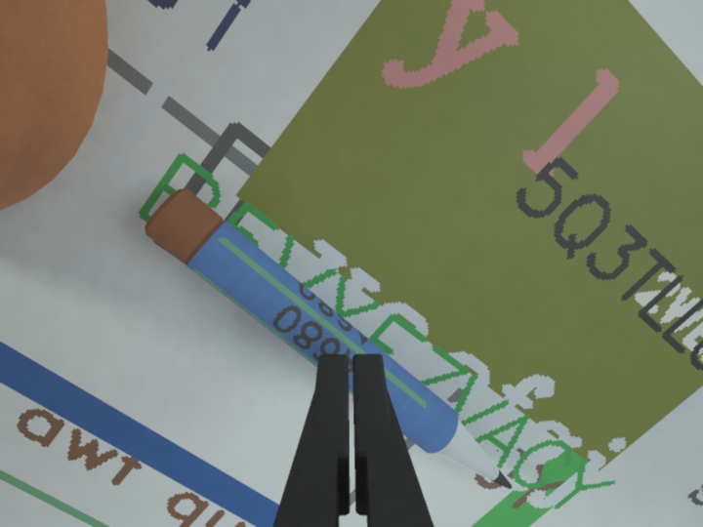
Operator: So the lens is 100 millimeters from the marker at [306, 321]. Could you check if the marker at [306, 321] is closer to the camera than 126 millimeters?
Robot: yes
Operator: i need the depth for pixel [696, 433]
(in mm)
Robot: 129 millimeters
